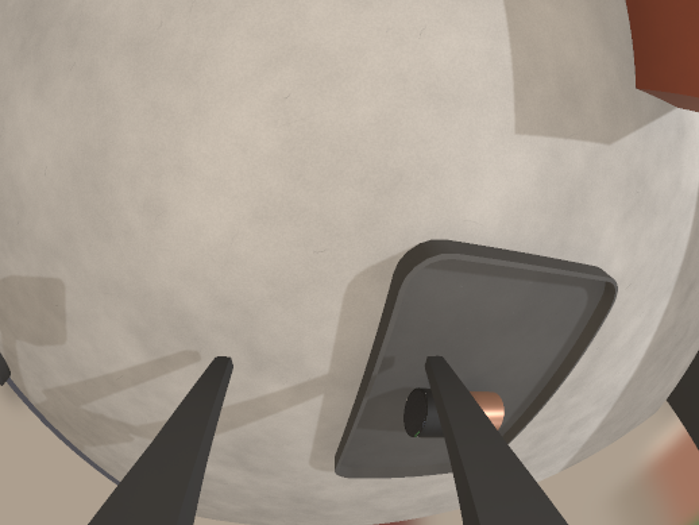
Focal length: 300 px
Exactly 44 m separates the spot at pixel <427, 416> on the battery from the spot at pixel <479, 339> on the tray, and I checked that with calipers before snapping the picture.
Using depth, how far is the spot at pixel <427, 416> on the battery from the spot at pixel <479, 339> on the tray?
That 44 m doesn't fit this picture. I'd estimate 44 mm.
